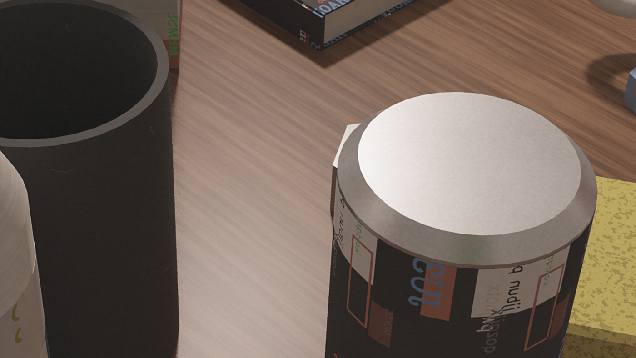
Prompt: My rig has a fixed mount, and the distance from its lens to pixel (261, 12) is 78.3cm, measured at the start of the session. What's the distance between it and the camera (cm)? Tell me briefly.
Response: From what you told me, 78.3cm.

